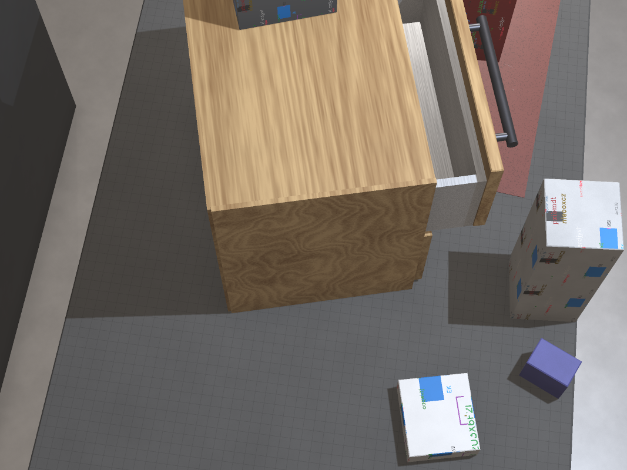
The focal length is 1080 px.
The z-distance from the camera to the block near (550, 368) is 43 inches.
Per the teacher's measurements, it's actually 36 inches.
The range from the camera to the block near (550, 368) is 36 inches.
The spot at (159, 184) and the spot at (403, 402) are 12 inches apart.
